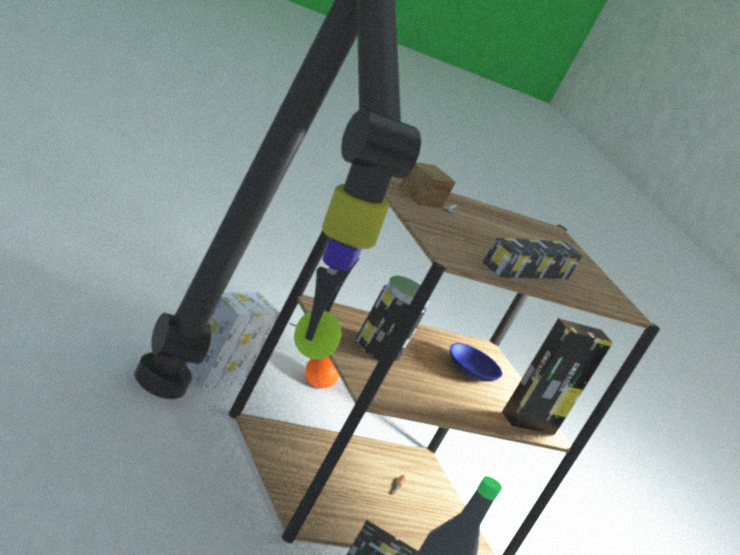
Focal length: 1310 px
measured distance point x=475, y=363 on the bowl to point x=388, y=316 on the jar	0.25 m
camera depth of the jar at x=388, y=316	2 m
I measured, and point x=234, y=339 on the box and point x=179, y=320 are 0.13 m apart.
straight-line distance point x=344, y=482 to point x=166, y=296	0.54 m
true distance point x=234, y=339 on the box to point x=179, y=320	0.13 m
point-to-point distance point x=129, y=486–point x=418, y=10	3.73 m
